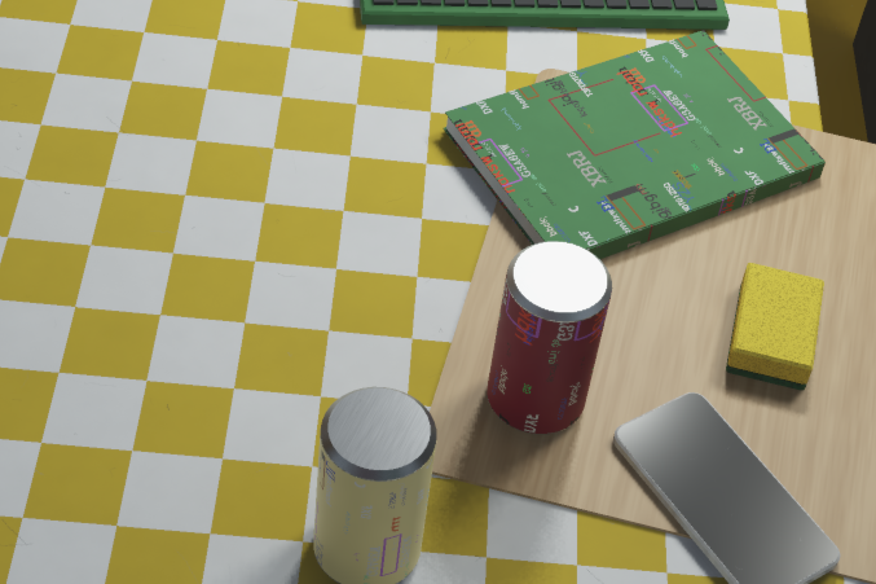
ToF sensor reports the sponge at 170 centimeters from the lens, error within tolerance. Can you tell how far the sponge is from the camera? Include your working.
Depth = 170.0 cm (given)
No estimate is needed, so the answer is 170.0 cm.
